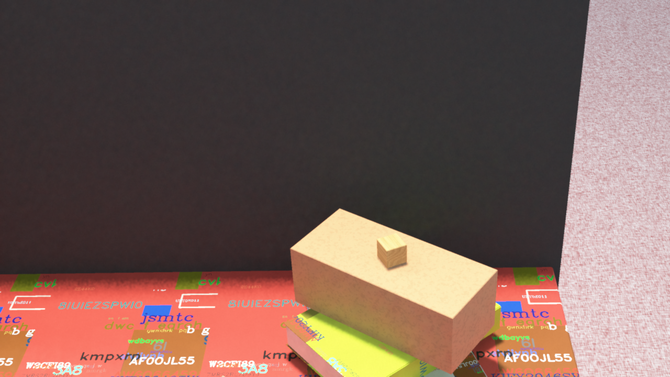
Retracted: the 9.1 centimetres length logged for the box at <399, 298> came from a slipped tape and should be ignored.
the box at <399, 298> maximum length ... 24.3 centimetres
